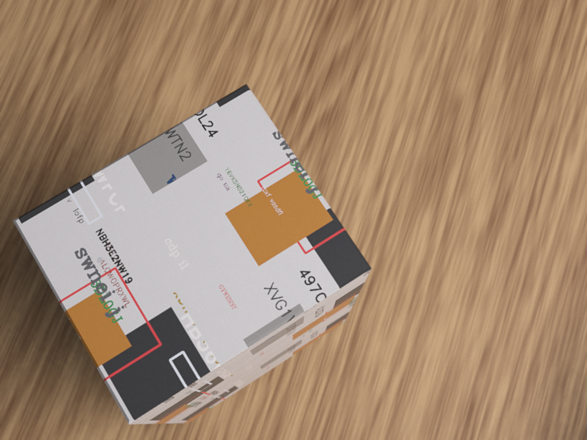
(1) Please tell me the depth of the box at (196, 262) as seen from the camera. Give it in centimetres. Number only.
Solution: 22.2
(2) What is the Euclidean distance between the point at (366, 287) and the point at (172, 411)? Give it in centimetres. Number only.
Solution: 12.6
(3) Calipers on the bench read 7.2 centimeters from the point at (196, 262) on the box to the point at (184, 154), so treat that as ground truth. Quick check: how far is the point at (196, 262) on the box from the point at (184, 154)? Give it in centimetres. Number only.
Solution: 7.2
